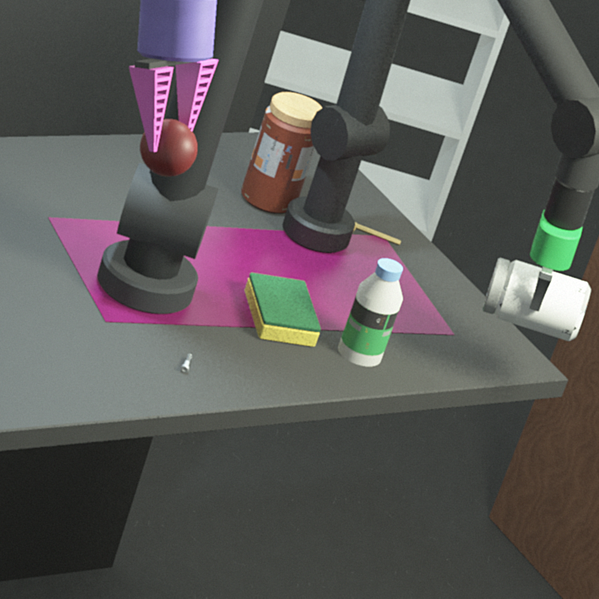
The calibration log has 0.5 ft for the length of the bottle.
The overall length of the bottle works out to 0.5 ft.
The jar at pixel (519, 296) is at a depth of 12.1 ft.
